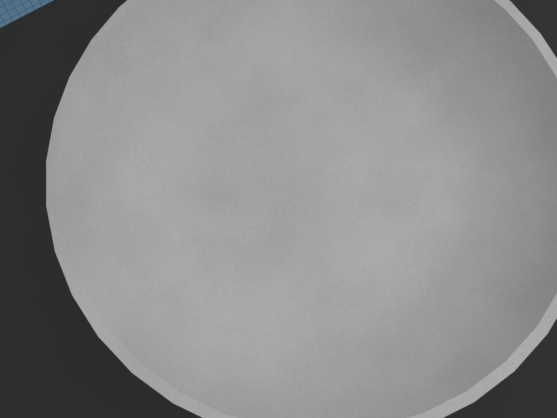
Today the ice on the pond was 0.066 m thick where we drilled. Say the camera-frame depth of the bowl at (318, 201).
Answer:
approx. 0.216 m
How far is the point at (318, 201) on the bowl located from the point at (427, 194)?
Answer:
approx. 0.032 m
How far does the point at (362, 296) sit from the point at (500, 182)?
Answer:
approx. 0.051 m
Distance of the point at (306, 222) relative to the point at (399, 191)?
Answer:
approx. 0.029 m
